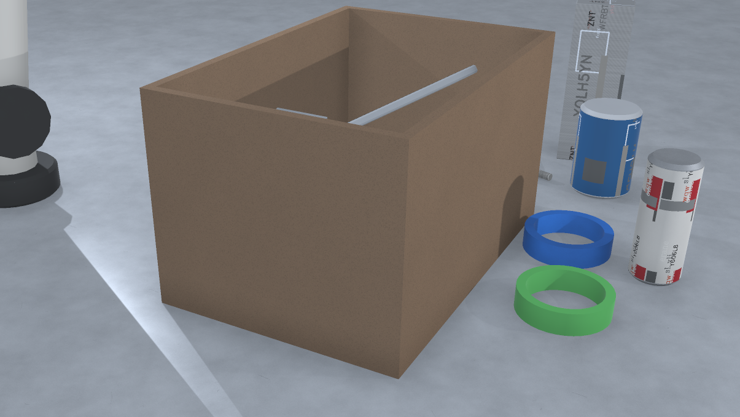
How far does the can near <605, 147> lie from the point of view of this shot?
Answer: 1.054 m.
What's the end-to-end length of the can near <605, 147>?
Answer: 0.125 m.
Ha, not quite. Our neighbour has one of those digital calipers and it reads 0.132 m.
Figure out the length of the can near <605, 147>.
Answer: 0.132 m.
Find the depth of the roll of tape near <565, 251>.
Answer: 0.974 m.
